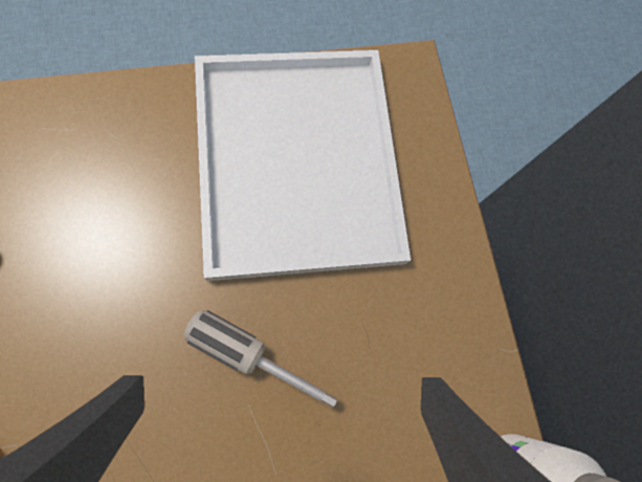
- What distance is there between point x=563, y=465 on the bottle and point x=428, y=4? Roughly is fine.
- approx. 140 cm
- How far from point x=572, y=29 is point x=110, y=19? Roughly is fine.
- approx. 133 cm
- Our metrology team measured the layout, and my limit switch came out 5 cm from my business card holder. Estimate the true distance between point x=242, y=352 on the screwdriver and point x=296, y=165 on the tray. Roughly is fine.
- approx. 16 cm
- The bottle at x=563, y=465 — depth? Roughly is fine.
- approx. 27 cm
